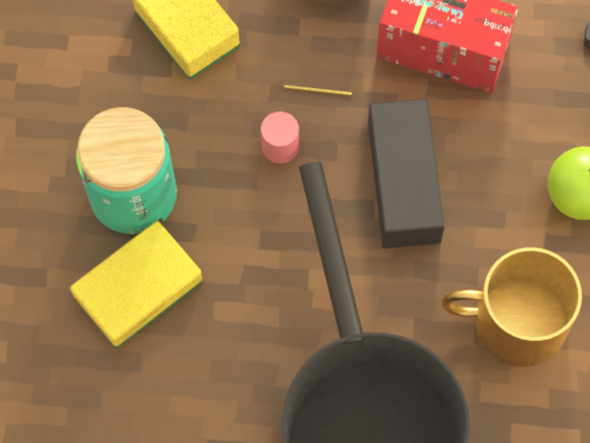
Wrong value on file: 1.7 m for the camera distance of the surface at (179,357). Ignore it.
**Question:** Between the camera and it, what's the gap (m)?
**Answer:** 1.66 m

